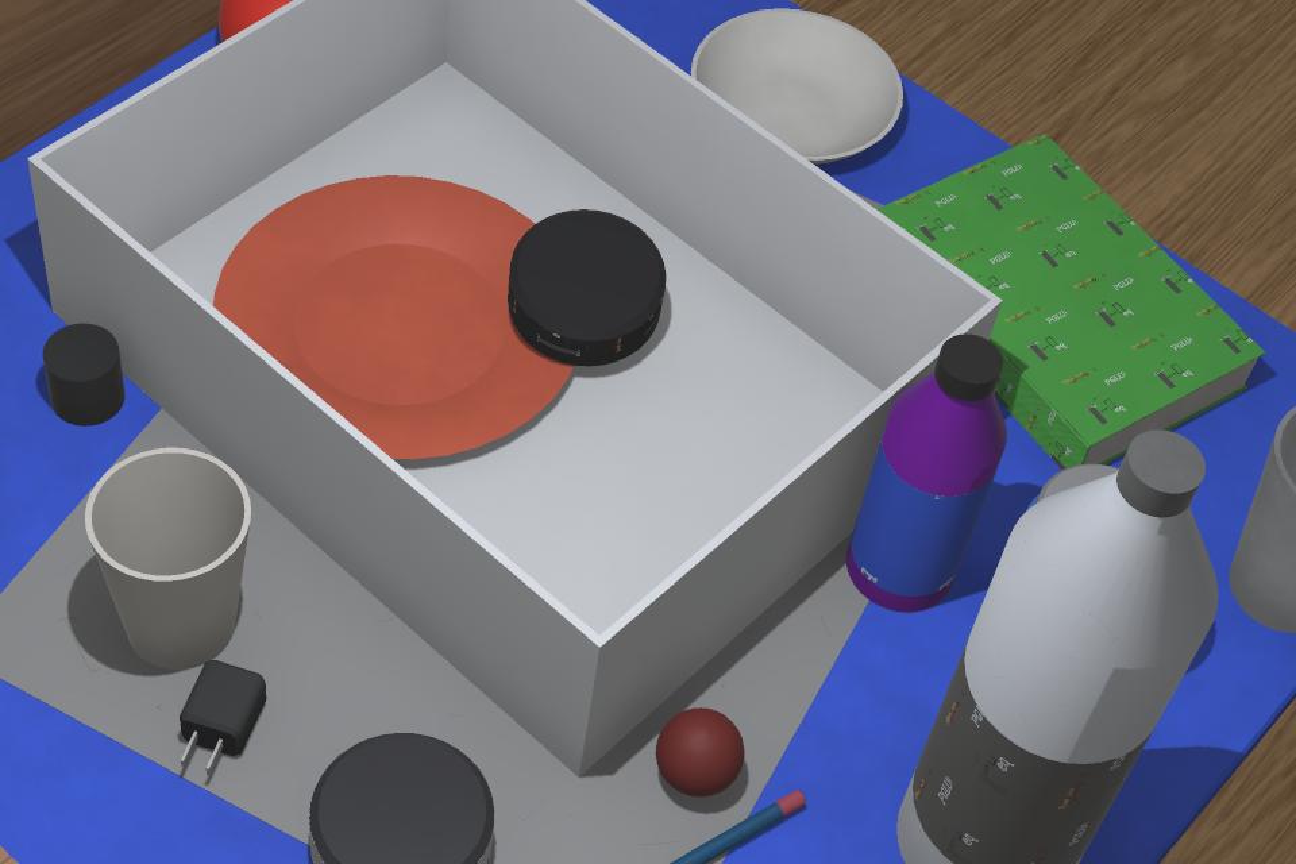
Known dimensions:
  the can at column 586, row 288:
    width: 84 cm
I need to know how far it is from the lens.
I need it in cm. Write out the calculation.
84 cm can't be right, so I'll go by the picture.
Real size ≈ 8.4 cm
Edges: (509, 287), (664, 287)
Size in the image = 664 - 509 = 155 px
Focal length ≈ 2270 px
Depth = focal length × real size / size in the image = 2270 × 8.4 / 155 = 123.0 cm
